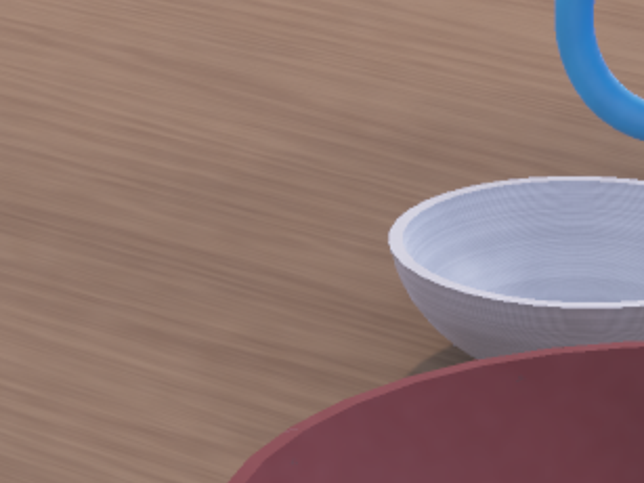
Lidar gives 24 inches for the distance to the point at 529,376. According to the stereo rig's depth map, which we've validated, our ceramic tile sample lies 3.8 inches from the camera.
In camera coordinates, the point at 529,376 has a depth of 24 inches.
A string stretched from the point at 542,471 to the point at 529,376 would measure 0.7 inches.
